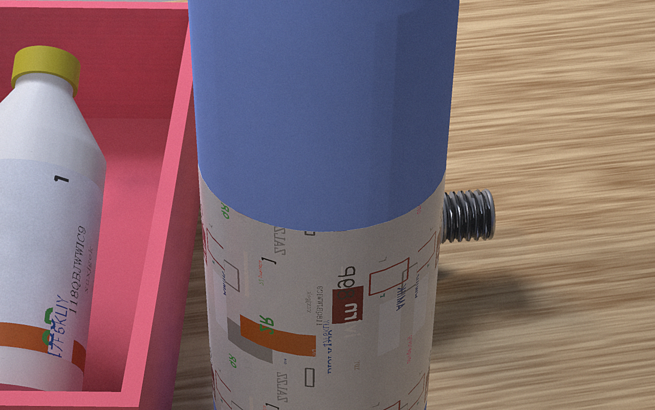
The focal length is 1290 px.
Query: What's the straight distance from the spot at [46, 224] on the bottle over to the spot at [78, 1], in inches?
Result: My estimate is 8.3 inches.
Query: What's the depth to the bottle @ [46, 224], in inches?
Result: Roughly 20.9 inches.
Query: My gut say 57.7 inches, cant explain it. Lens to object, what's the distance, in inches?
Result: Estimated at 20.9 inches.
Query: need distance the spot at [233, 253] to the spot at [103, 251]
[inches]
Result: I get 8.7 inches.
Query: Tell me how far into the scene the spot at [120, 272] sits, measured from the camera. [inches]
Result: I'd estimate 25.1 inches.
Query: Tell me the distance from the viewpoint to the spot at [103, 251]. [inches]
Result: Somewhere near 25.5 inches.
